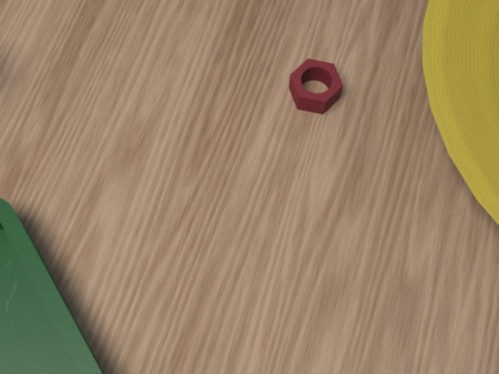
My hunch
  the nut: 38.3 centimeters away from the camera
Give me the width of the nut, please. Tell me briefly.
Close to 2.1 centimeters.

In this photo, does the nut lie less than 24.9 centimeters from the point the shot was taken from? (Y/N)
N

